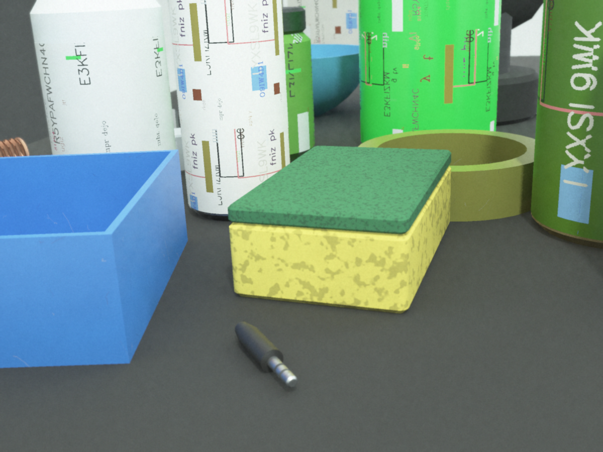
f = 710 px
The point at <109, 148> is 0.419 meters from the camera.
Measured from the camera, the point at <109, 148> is 0.419 meters away.
